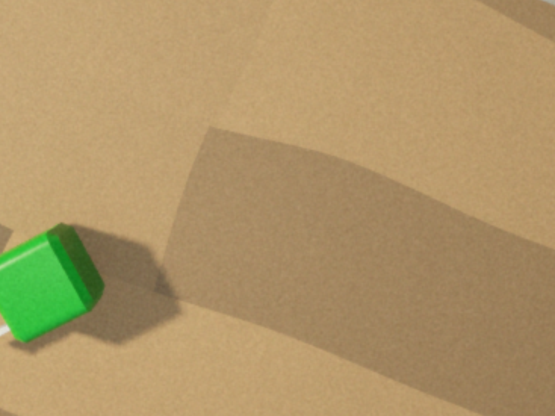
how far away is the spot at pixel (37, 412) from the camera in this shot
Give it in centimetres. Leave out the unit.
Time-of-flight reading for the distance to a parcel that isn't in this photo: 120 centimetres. 22.6
